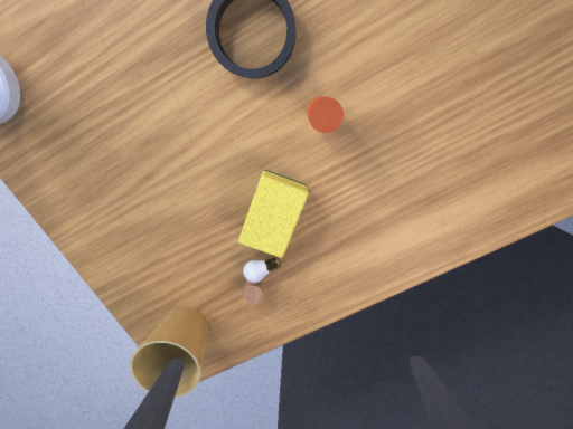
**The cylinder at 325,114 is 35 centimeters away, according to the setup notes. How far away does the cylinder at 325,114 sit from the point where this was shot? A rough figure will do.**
35 centimeters from the camera.

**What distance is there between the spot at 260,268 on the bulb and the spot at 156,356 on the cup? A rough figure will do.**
It comes to 19 centimeters.

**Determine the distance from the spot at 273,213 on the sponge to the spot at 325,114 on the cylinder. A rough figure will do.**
It comes to 13 centimeters.

